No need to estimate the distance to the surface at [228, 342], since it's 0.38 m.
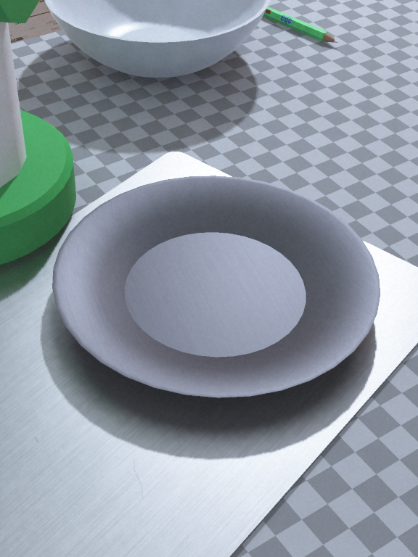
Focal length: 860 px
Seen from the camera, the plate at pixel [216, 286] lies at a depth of 0.407 m.
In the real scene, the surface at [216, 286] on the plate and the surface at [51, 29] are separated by 1.781 m, point to point.
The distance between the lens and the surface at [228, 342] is 0.38 m.
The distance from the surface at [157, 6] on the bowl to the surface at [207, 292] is 0.29 m.
